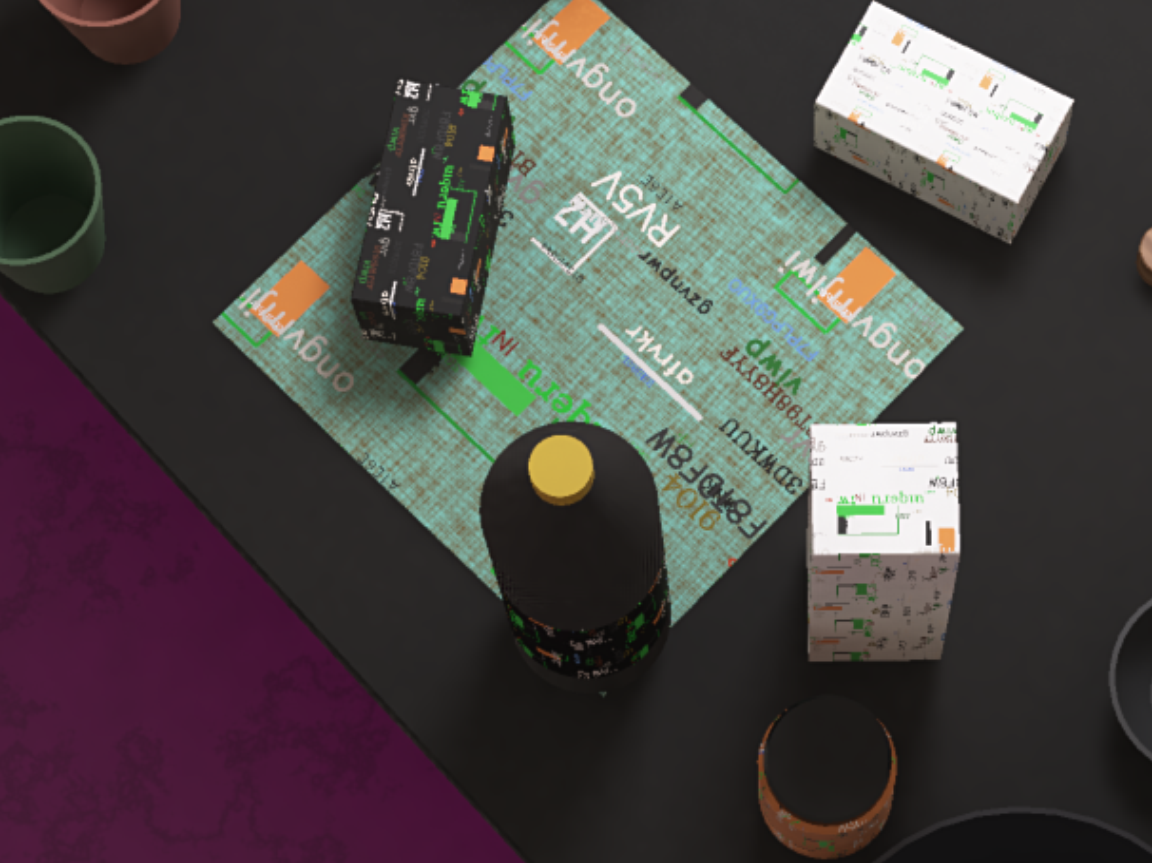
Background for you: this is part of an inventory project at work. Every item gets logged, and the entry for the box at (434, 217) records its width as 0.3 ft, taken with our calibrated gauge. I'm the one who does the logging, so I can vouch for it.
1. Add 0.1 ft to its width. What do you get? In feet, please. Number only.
0.4
